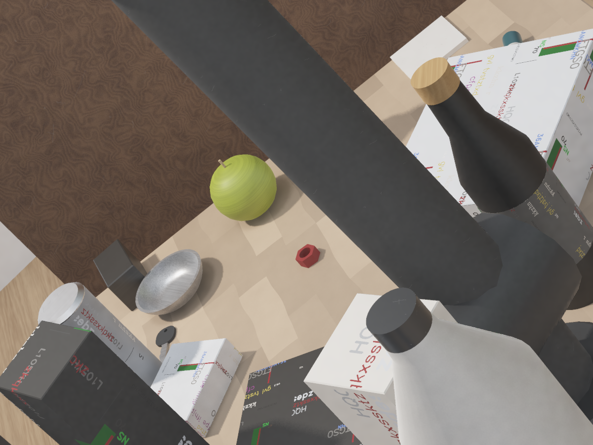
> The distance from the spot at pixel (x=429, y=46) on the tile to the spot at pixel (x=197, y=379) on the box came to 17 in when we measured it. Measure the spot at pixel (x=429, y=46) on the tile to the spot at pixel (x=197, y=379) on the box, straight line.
You said it's 17 in.
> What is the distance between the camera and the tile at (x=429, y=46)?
The camera is 60.3 in from the tile at (x=429, y=46).
